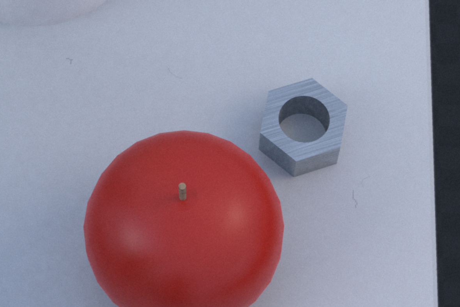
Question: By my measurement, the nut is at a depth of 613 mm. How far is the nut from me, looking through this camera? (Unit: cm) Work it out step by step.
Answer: Depth ≈ 61.3 cm (as stated)
No estimate is needed, so the answer is 61.3 cm.
